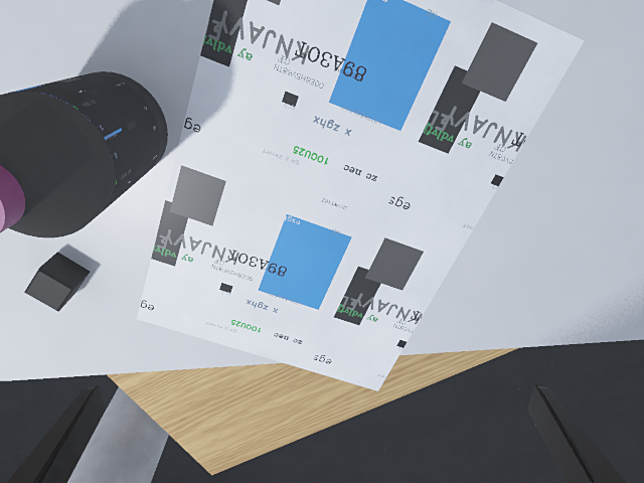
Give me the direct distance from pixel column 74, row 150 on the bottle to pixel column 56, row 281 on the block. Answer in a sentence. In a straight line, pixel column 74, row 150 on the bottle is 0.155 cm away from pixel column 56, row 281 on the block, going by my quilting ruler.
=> It looks closer to 0.155 m, so I'd double-check that 0.155 cm.
